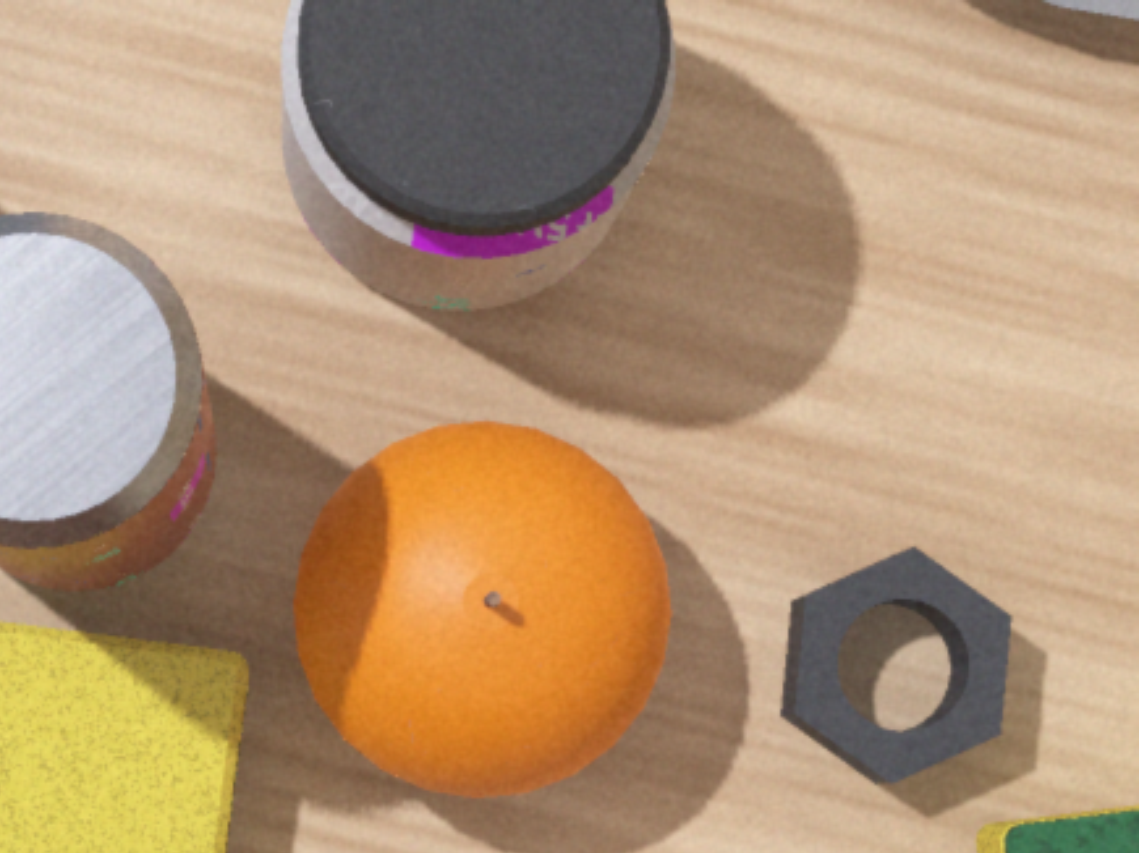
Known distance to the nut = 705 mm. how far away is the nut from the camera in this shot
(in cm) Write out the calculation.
Distance from the camera ≈ 70.5 cm (given)
So the depth is 70.5 cm.
